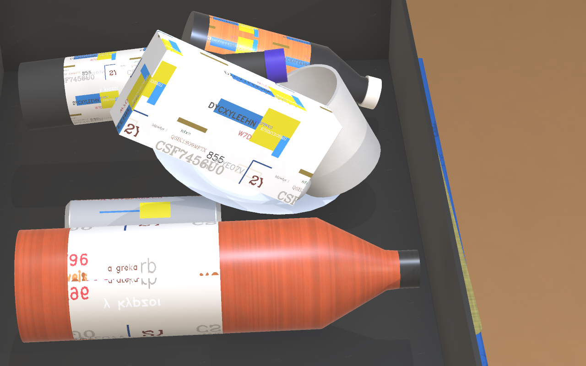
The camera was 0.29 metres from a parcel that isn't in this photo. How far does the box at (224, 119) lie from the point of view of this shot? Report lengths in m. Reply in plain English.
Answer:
Roughly 1.27 metres from the viewpoint.
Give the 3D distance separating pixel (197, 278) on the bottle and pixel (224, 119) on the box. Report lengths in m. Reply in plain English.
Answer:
They're about 0.14 metres apart.
